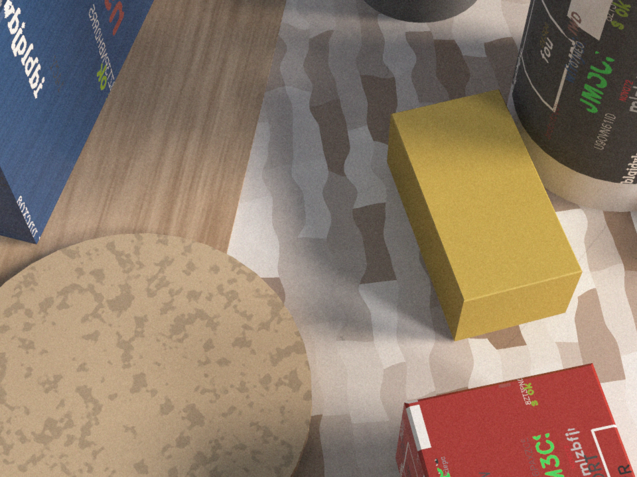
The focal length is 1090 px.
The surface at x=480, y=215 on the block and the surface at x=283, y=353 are 6.4 cm apart.
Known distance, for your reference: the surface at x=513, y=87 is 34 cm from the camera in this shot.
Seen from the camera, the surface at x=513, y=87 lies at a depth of 34 cm.
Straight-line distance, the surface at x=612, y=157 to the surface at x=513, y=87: 4.2 cm.
